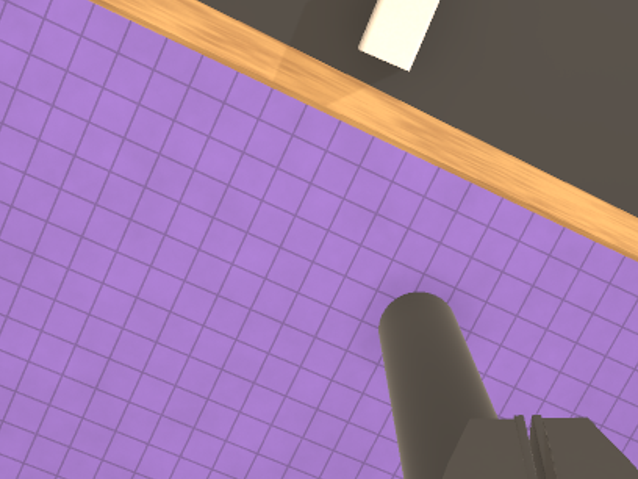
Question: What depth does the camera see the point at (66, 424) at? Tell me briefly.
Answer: Looks like 104 cm.

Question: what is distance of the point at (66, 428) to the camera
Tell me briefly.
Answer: Close to 104.1 cm.

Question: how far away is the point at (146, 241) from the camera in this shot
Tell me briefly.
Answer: The point at (146, 241) sits about 98.3 cm away.

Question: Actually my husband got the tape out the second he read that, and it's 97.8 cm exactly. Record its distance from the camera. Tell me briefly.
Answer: I'll go with the given 97.8 cm.

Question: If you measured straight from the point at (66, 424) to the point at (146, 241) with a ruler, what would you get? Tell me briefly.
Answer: It comes to 23.7 cm.

